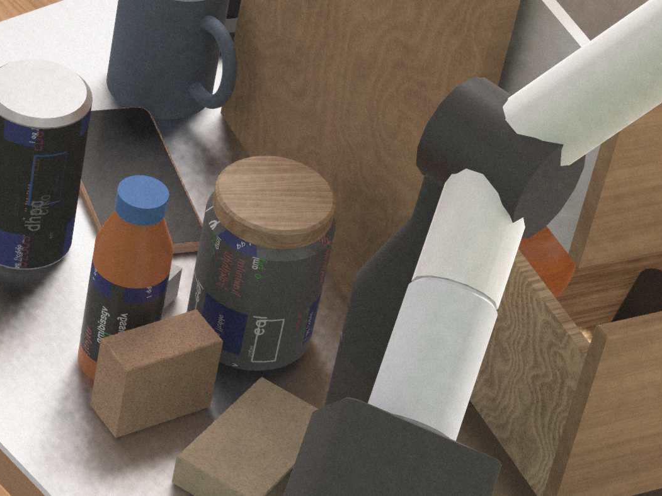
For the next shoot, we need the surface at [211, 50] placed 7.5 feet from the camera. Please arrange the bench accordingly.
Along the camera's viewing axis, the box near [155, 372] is 5.4 feet out.
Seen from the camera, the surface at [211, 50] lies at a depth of 6.1 feet.
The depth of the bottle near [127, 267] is 5.3 feet.
